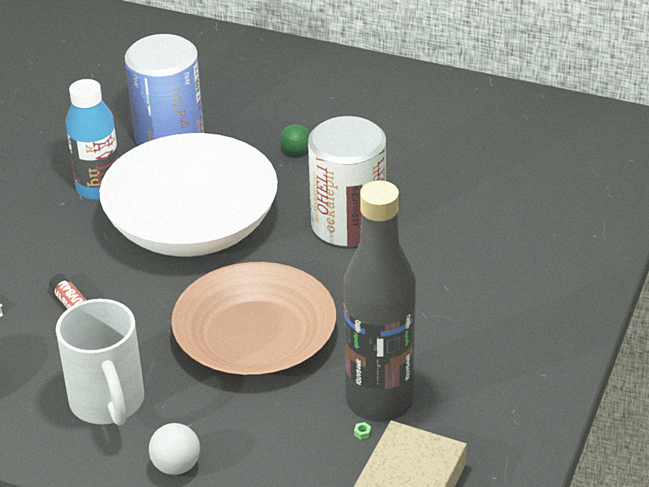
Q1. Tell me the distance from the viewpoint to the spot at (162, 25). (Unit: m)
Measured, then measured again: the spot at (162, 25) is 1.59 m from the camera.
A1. 1.59 m

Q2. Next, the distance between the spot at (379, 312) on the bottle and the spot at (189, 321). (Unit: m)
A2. approximately 0.2 m

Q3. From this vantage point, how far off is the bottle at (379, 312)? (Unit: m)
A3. approximately 1.11 m

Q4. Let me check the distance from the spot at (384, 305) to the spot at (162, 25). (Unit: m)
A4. approximately 0.58 m

